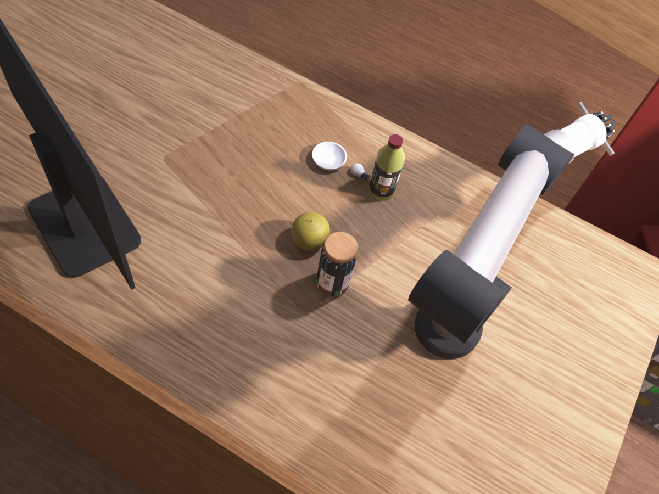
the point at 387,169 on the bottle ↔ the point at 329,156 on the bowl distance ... 0.2 meters.
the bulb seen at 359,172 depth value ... 1.53 meters.
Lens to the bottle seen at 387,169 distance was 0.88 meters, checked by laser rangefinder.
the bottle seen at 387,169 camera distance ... 0.88 meters.
